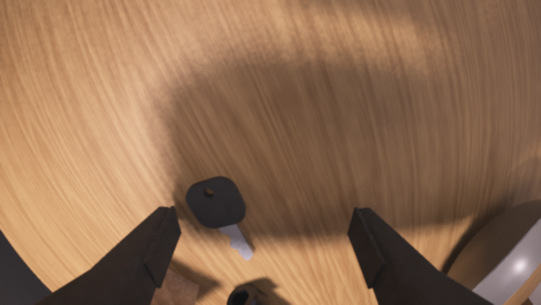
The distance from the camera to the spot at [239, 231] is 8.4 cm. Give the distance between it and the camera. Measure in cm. 8.4 cm
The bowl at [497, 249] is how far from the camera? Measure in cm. ~6.2 cm
